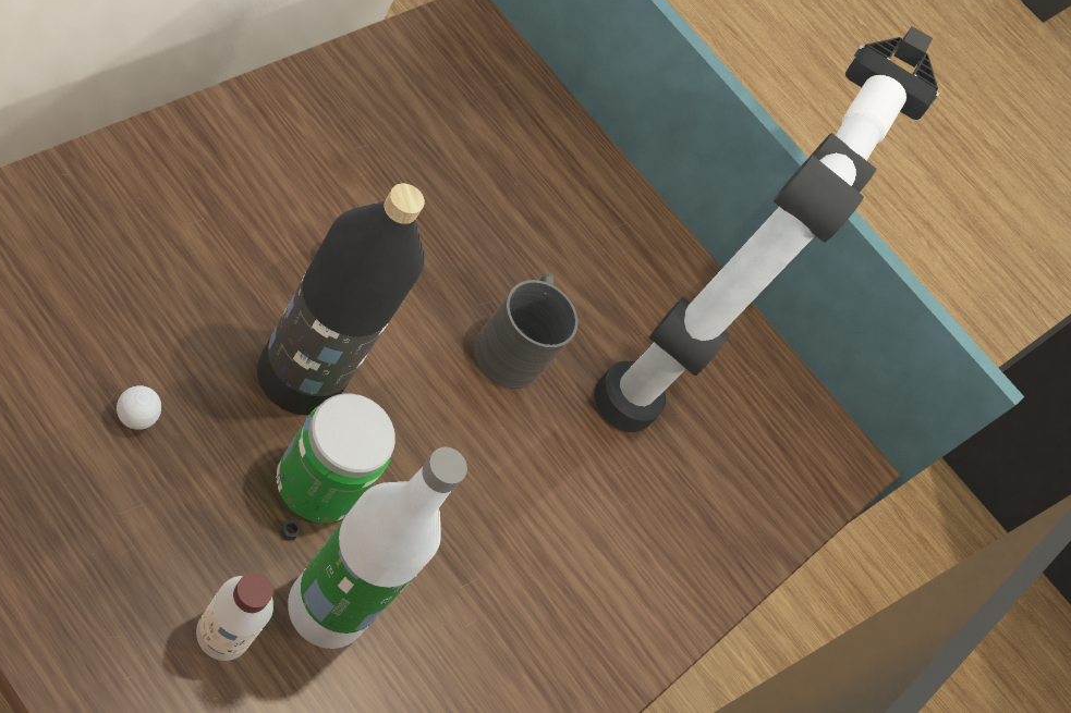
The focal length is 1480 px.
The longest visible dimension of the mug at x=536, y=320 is 0.12 m.
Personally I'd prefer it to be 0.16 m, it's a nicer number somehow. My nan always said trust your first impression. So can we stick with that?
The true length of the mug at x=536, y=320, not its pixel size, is 0.12 m.
